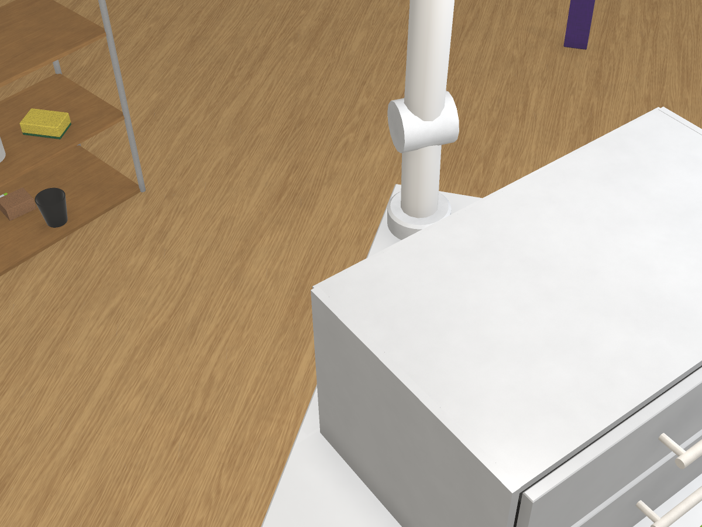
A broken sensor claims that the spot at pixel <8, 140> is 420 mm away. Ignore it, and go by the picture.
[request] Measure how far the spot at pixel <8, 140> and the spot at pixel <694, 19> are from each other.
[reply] 2240 mm
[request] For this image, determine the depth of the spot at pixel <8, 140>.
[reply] 2395 mm from the camera.
